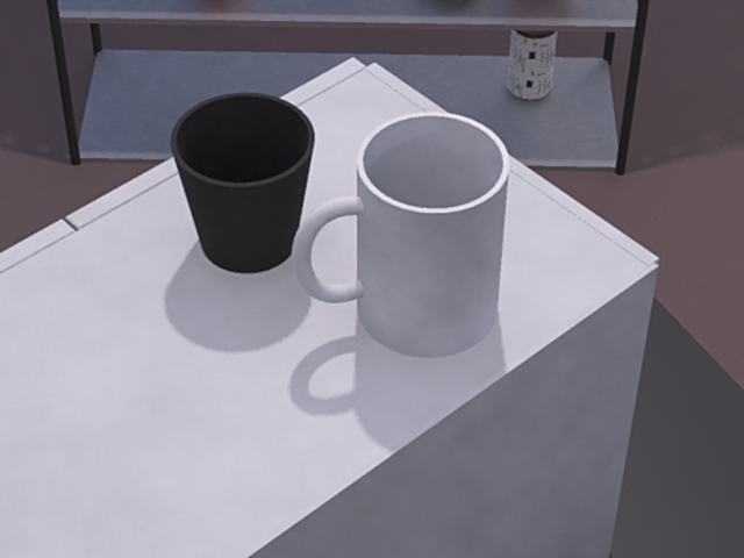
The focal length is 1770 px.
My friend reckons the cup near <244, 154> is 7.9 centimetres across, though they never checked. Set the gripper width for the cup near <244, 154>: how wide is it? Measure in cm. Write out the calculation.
Distance from the camera ≈ 94.7 cm
Endpoints: (188, 200), (311, 162)
Apparent size = √((311 − 188)² + (200 − 162)²) = 129 px
Physical size = distance from the camera × apparent size / focal length = 94.7 × 129 / 1770 = 6.9 cm
